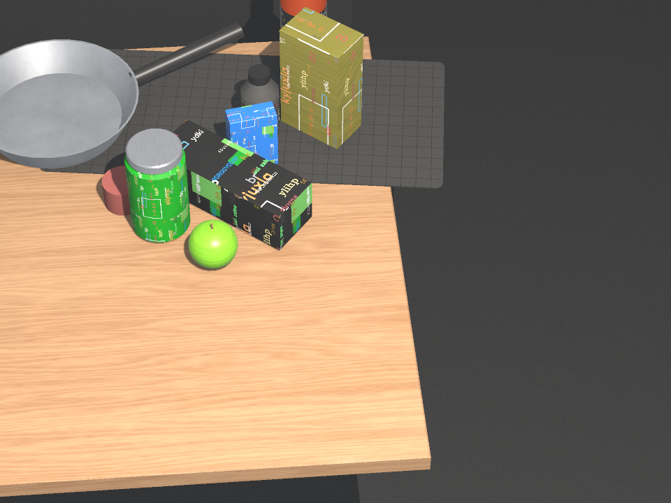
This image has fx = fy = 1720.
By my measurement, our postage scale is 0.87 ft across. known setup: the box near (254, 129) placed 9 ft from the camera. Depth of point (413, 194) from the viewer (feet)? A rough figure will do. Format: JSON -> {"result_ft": 13}
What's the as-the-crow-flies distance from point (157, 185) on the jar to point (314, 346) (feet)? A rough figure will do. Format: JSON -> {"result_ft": 1}
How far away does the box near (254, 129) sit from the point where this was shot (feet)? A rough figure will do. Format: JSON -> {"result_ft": 9}
